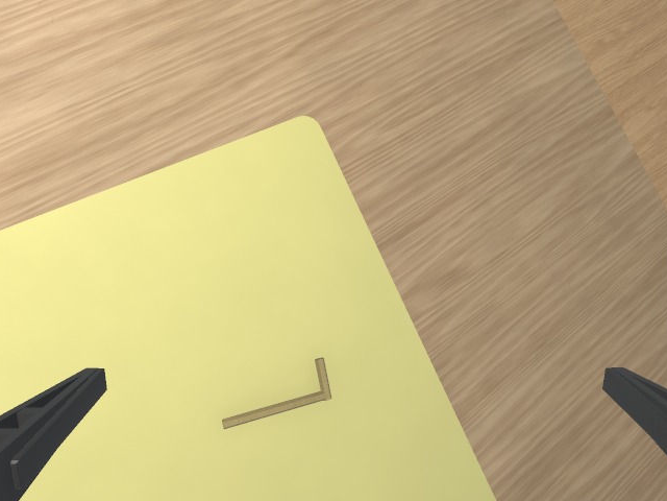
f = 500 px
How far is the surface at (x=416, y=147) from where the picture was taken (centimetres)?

That's 42.9 cm.

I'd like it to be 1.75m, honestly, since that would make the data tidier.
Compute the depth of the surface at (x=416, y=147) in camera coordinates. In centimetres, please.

The surface at (x=416, y=147) sits about 42.9 cm away.

